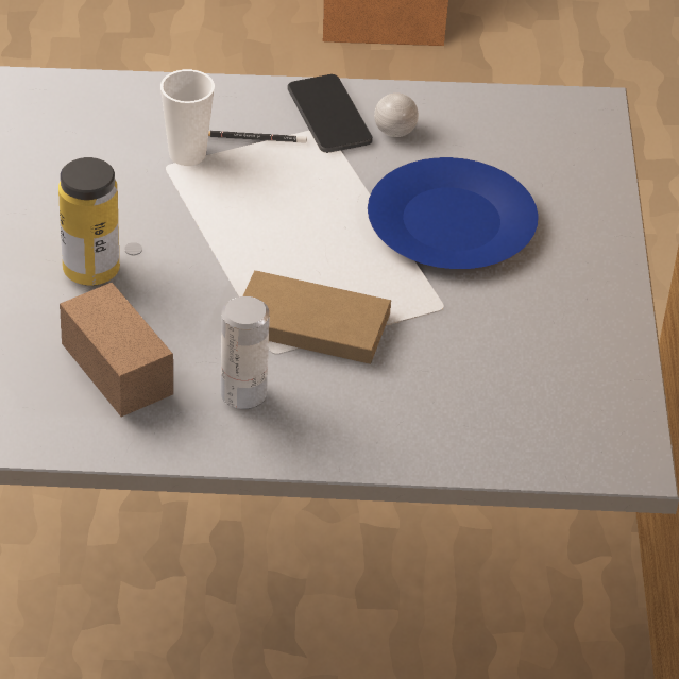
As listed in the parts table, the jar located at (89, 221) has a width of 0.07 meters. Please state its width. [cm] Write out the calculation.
True size = 7.0 cm (given)
Answer: 7.0 cm
